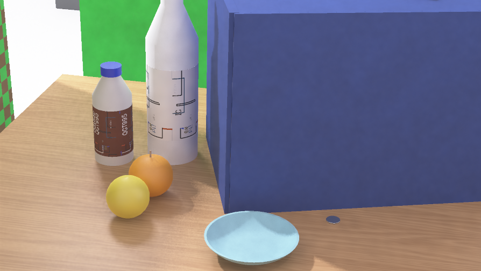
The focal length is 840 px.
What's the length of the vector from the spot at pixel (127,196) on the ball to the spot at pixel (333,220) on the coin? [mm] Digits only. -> 274
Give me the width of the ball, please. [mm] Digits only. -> 55
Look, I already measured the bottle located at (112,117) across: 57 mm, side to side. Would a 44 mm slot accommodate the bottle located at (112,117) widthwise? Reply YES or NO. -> NO.
